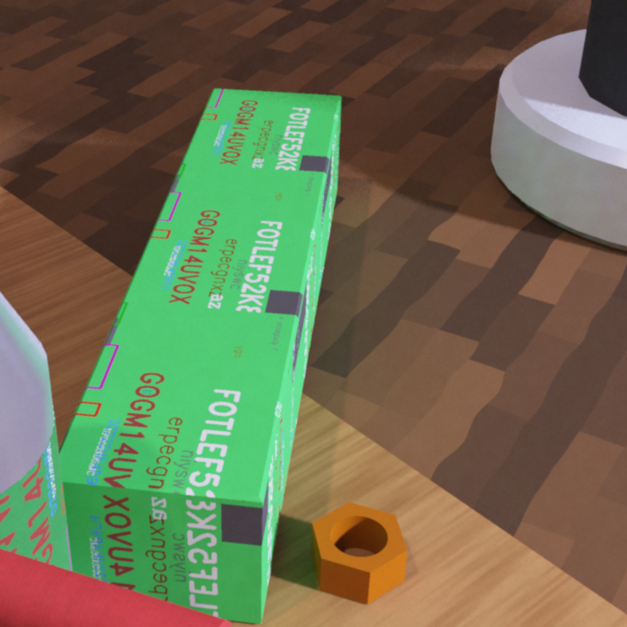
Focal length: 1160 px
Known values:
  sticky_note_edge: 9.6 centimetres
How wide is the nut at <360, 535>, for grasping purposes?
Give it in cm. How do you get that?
Distance: about 25.6 cm
Edges: (311, 548), (406, 558)
Span in the image = sqrt((406 - 311)^2 + (558 - 548)^2) = 96 px
Actual span = distance * span in the image / focal length = 25.6 * 96 / 1160 = 2.1 cm
